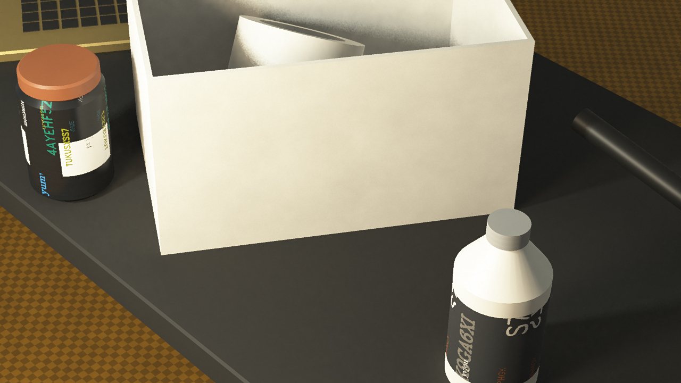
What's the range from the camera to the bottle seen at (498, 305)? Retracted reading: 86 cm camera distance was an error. about 94.4 cm
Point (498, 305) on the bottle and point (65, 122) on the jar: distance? about 39.7 cm
